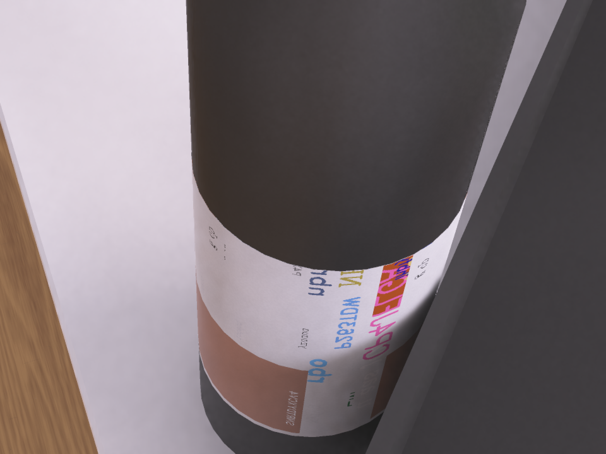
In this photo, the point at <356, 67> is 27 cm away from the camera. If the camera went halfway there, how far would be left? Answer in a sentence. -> That would be 13.5 cm.
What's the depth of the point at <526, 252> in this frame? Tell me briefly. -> 56.3 cm from the camera.
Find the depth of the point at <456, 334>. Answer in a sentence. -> That's 53.1 cm.
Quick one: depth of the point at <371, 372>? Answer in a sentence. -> The camera is 41.1 cm from the point at <371, 372>.
